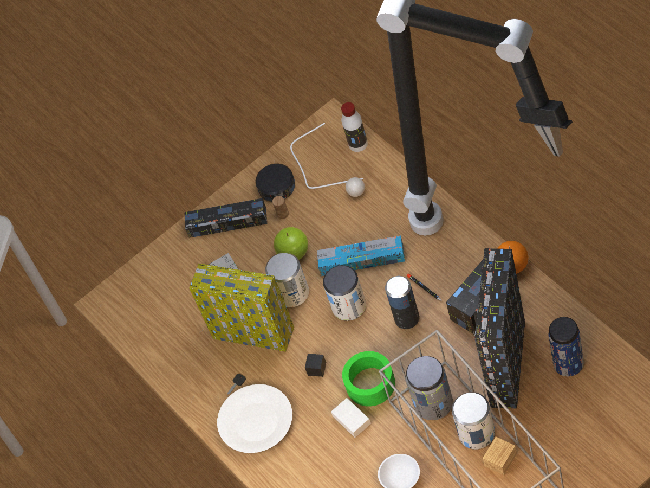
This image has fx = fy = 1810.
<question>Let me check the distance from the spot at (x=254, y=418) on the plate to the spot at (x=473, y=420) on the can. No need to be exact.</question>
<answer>about 0.5 m</answer>
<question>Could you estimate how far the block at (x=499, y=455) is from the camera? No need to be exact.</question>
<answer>about 3.5 m</answer>
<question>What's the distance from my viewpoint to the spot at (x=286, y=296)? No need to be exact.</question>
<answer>about 3.8 m</answer>
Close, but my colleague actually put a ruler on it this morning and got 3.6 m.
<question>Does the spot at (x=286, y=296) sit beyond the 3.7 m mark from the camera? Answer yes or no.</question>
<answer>no</answer>
